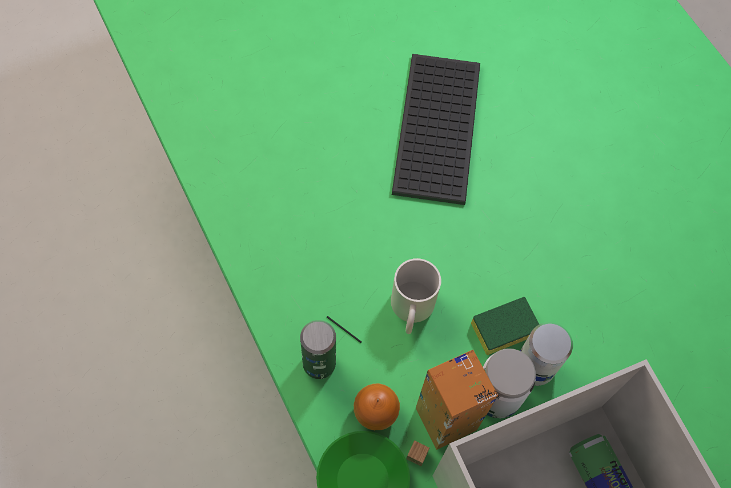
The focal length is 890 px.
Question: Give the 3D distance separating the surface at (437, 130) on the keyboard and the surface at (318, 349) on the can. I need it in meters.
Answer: 0.5 m

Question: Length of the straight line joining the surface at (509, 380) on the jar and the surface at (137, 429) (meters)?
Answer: 1 m

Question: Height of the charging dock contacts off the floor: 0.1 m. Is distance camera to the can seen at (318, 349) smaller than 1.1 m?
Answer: No

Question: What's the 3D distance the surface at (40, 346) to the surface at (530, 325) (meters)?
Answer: 1.2 m

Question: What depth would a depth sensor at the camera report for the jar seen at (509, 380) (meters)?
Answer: 1.3 m

